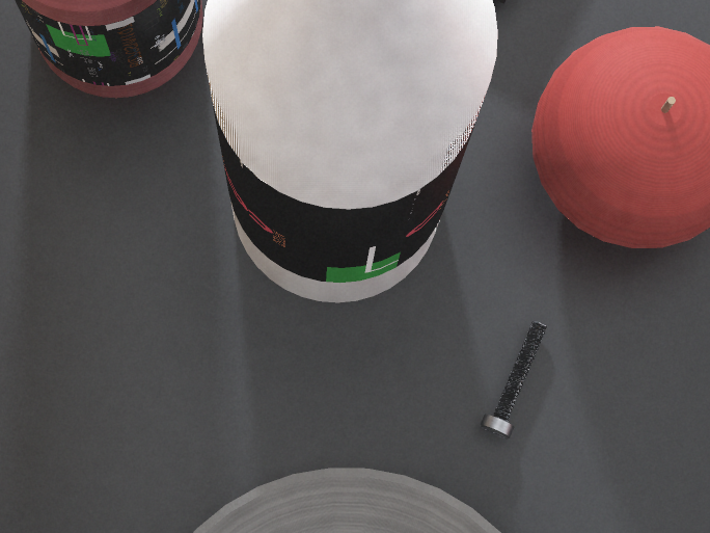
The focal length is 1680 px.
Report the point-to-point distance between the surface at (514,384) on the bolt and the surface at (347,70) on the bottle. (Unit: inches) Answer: 9 in
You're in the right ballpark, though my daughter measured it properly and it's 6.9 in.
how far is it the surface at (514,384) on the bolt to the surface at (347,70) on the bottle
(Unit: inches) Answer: 6.9 in
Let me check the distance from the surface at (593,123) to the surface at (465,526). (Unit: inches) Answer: 4.3 in
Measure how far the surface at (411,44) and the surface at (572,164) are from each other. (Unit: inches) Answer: 5.5 in
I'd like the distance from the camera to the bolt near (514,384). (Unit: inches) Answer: 17.9 in
